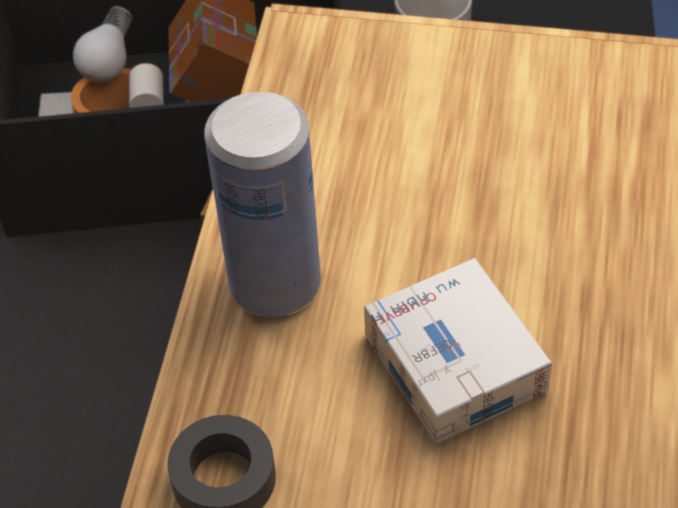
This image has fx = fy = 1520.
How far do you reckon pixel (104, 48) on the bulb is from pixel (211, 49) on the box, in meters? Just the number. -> 0.128
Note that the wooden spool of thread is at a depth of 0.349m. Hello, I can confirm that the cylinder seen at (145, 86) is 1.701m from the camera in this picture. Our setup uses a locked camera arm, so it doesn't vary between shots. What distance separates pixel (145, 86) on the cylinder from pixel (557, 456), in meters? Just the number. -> 0.946
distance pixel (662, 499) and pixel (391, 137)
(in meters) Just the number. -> 0.317
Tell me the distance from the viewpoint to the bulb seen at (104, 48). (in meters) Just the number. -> 1.728
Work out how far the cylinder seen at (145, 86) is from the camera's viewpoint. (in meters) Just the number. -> 1.701
